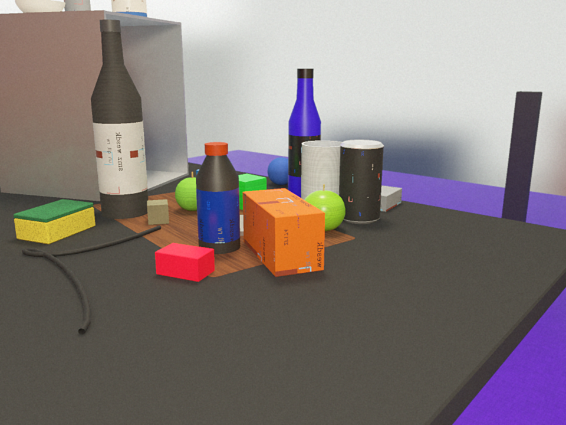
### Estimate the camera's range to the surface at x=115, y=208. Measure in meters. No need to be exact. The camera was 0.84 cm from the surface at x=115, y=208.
Roughly 0.84 m. The 0.84 cm figure must have the wrong number or unit.

